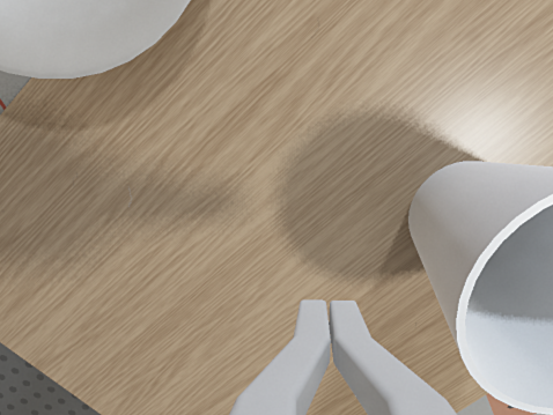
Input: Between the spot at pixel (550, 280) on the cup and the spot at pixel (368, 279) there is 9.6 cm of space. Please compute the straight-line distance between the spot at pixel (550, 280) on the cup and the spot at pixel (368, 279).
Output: 9.6 cm
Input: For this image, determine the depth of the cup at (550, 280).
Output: 18.1 cm
